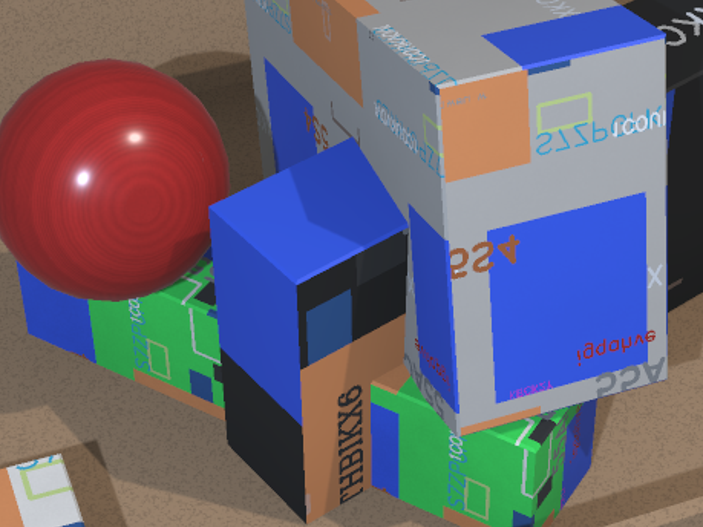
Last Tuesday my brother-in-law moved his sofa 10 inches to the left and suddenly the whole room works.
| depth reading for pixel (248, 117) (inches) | 27.7 |
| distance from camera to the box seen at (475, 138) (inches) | 19 |
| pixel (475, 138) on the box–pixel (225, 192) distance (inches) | 3.7 |
